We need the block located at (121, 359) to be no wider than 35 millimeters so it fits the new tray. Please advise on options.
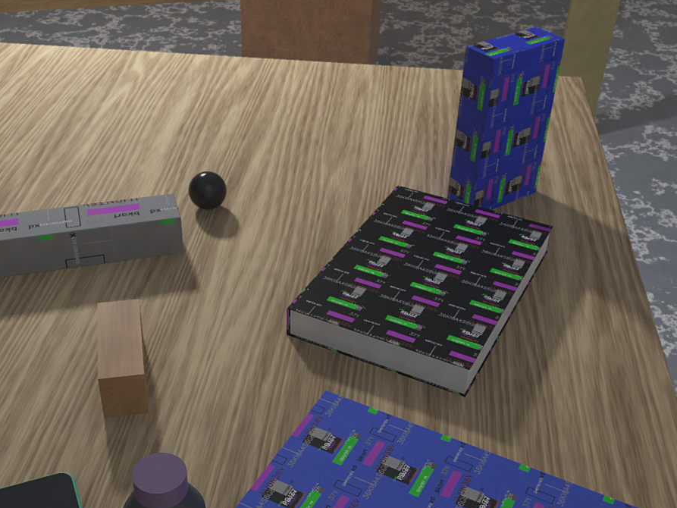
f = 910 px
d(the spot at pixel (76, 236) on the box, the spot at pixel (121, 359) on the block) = 188 millimeters
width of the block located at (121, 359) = 34 millimeters
